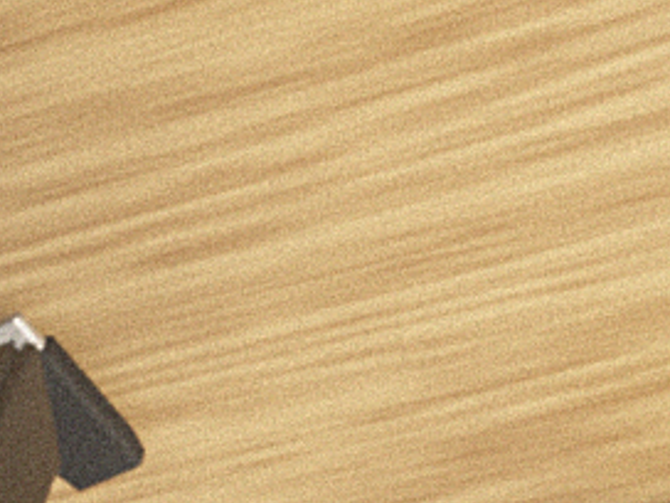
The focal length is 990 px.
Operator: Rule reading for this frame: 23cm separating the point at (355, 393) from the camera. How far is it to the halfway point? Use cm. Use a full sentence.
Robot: Going by the figure you gave, it's 11.5 cm.
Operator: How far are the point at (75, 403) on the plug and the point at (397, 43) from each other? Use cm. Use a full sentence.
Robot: The point at (75, 403) on the plug and the point at (397, 43) are 10.8 cm apart.
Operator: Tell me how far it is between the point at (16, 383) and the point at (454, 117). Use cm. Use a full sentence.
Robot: Taking depth into account, the point at (16, 383) and the point at (454, 117) are 11.4 cm apart.
